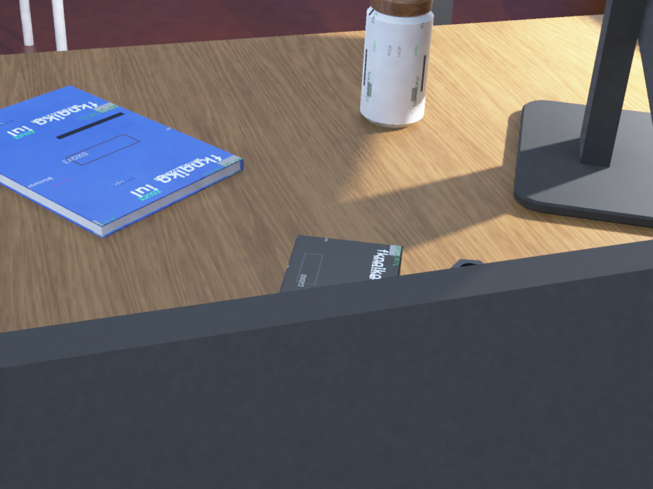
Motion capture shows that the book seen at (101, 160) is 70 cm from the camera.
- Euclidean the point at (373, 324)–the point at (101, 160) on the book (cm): 43.3
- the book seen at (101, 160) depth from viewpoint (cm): 70
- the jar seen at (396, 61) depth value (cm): 75.6
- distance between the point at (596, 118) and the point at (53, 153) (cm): 38.6
